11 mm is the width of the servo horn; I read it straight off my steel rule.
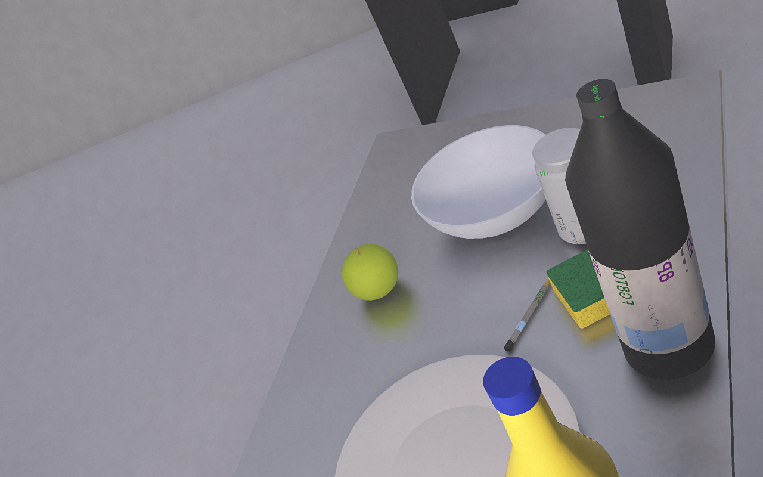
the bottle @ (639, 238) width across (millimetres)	84
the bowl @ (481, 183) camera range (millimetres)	1110
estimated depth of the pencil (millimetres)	906
